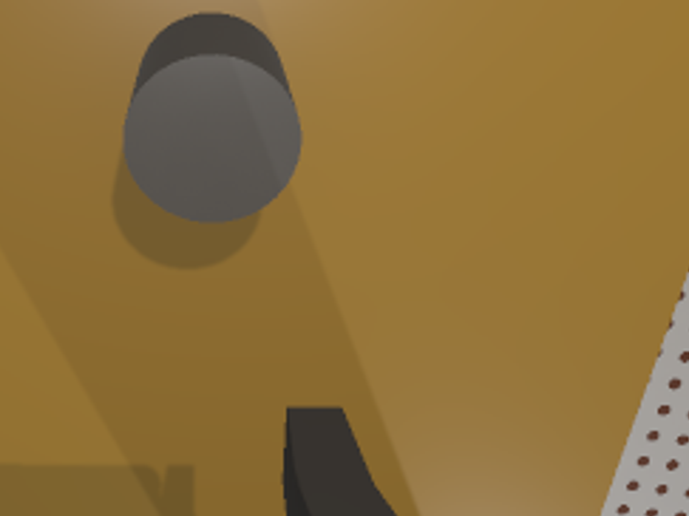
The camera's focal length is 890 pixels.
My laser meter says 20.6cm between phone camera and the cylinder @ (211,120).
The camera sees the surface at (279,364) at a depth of 29.8cm.
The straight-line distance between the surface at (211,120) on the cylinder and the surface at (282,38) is 5.3cm.
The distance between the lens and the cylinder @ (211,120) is 20.6cm.
